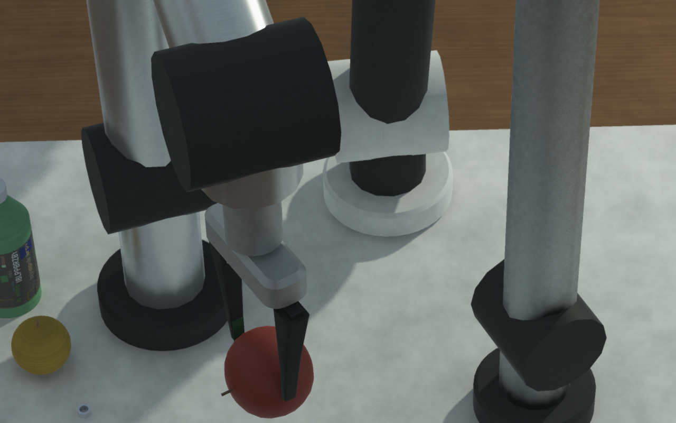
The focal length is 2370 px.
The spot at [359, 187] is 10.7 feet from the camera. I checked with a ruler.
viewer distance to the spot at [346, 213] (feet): 10.7
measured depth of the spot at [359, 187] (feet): 10.7
